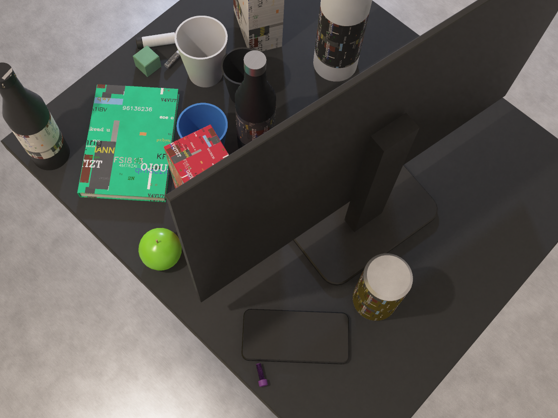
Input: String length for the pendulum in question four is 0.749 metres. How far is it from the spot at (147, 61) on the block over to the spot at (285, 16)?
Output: Close to 0.263 metres.
